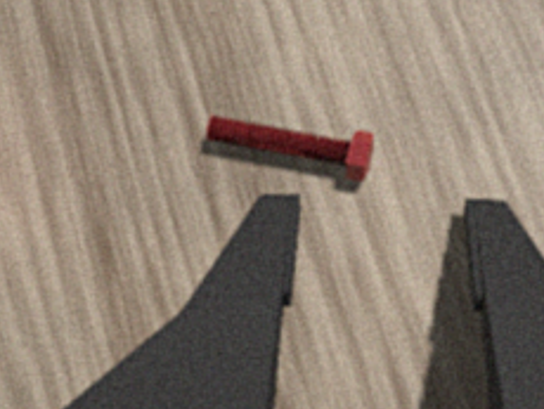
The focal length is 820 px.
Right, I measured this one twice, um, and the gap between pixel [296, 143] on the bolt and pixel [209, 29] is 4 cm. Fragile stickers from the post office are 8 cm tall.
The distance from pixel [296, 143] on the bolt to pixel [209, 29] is 4 cm.
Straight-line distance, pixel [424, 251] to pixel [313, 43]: 6 cm.
